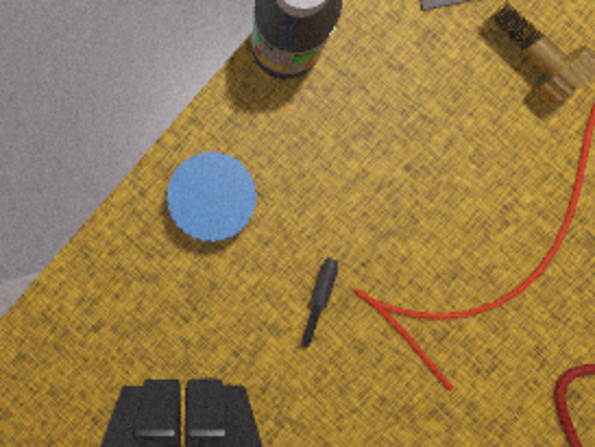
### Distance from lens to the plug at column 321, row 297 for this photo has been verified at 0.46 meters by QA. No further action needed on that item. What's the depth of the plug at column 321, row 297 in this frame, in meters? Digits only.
0.46

